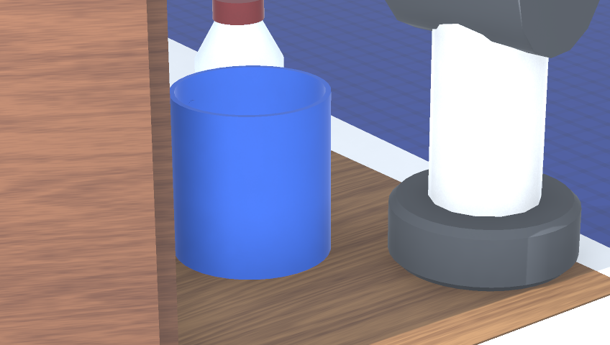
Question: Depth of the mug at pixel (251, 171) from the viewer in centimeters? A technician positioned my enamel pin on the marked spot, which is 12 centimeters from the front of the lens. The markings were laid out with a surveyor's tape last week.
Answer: Around 87.8 centimeters.

